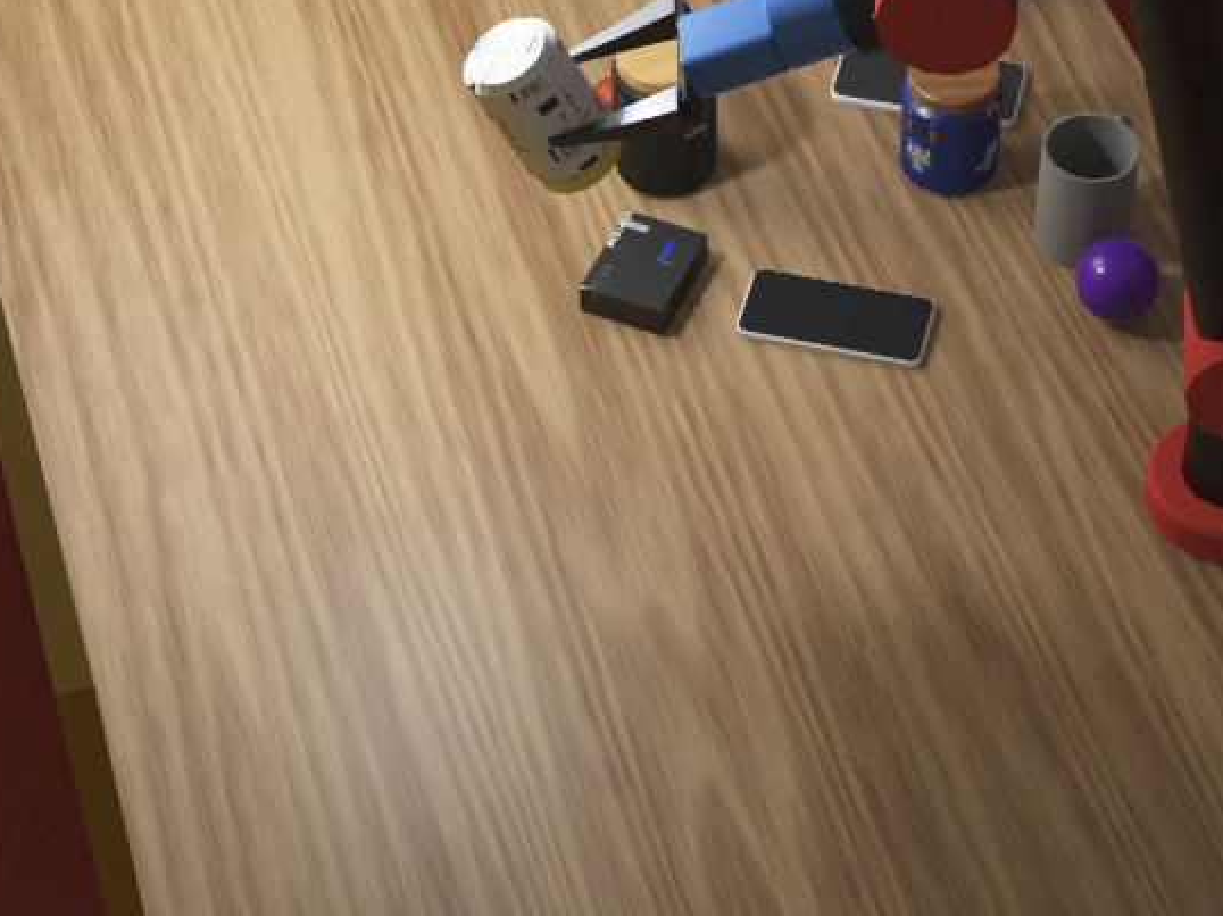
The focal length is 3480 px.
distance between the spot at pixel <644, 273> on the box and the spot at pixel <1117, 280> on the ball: 1.2 ft
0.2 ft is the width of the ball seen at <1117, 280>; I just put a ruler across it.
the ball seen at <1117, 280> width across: 0.2 ft
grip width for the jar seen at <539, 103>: 0.2 ft
